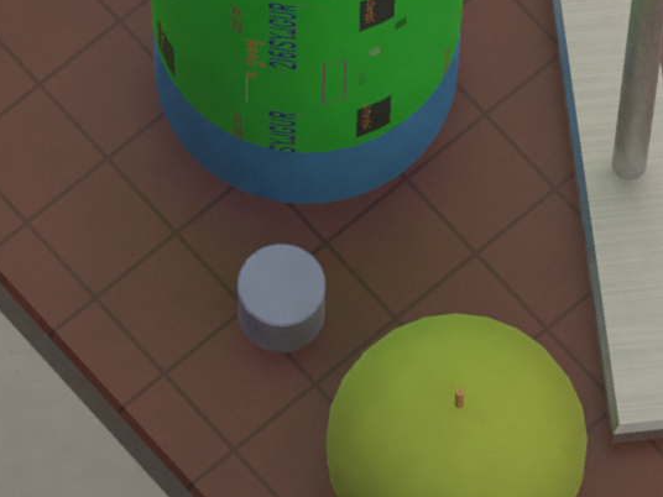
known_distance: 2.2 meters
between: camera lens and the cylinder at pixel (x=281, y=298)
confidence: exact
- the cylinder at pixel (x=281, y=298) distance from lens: 2.2 meters.
